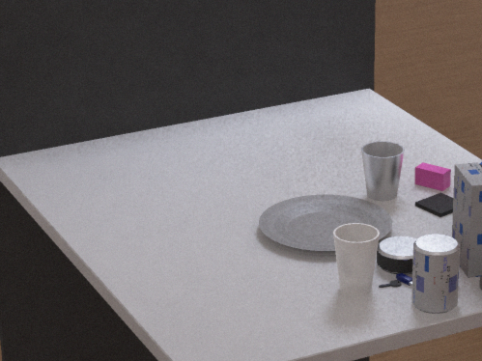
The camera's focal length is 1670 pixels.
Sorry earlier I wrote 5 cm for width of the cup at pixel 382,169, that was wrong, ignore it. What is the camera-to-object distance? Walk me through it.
Actual size ≈ 6.5 cm
Edge pixels: (364, 170), (400, 170)
Size in pixels = 400 − 364 = 36 px
Depth = focal length × actual size / size in pixels = 1670 × 6.5 / 36 = 301.5 cm
